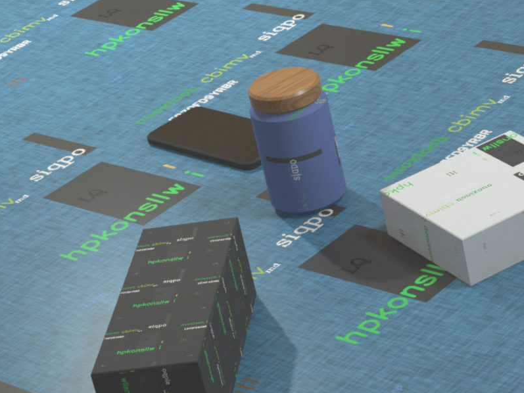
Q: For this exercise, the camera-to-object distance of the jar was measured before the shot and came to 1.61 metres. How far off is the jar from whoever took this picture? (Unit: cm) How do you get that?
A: Distance = 161.0 cm (given)
There's nothing to calculate: the depth is 161.0 cm.
